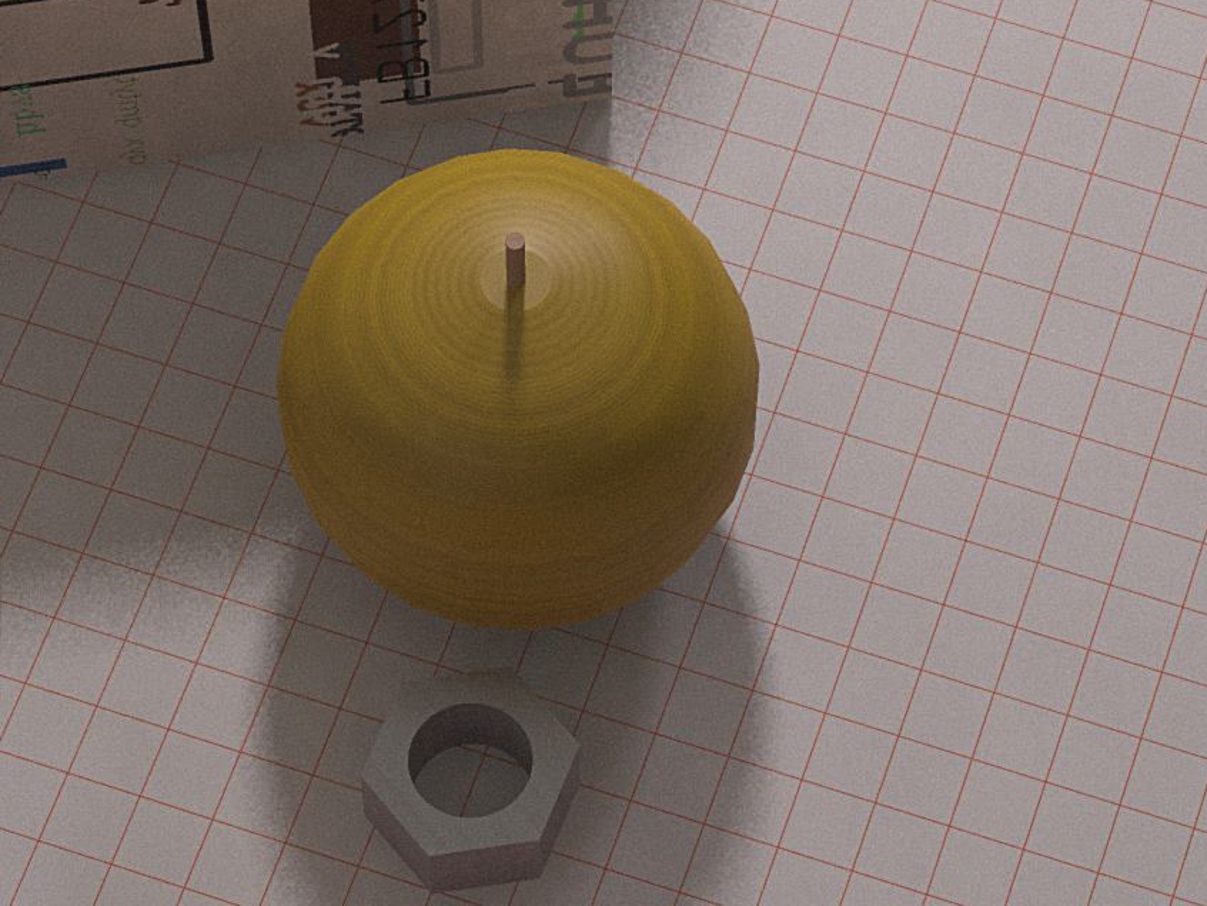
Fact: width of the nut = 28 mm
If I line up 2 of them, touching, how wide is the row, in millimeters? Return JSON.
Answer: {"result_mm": 56}
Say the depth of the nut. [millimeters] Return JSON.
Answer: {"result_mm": 615}
